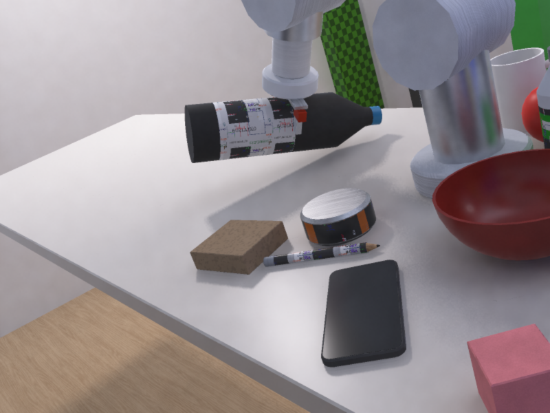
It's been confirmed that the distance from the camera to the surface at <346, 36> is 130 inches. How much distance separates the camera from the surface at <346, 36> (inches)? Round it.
130
